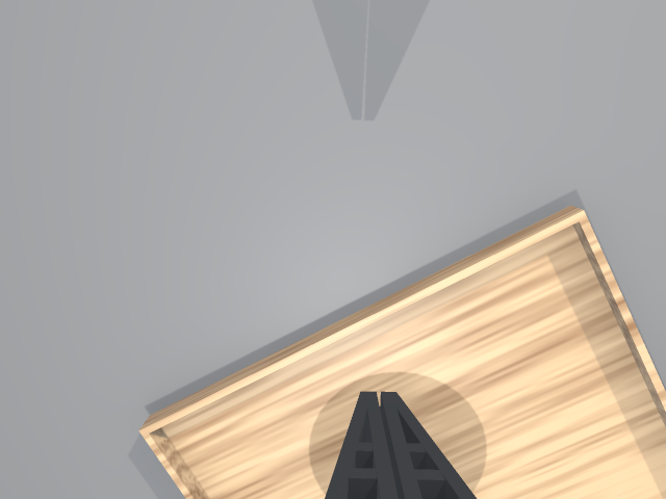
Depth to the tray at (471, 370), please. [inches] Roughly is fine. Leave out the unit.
9
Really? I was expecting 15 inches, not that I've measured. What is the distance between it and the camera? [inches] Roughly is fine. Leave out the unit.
9
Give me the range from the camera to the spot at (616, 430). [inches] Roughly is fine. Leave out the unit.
10
